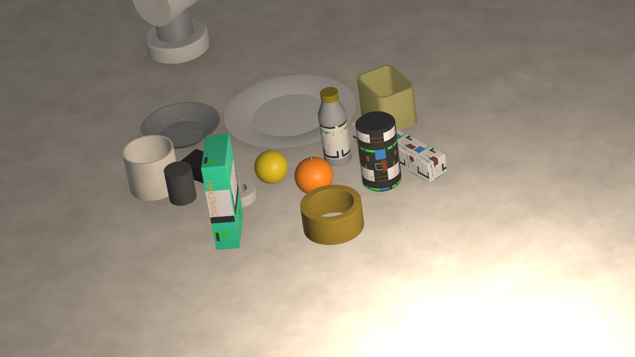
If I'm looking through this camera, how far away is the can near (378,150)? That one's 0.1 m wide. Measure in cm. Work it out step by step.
Real size: about 10.0 cm (from the question)
Edges: (358, 153), (398, 148)
Size in the image = sqrt((398 - 358)^2 + (153 - 148)^2) = 40 px
Focal length: about 1830 px
Depth = focal length * real size / size in the image = 1830 * 10.0 / 40 = 457.5 cm
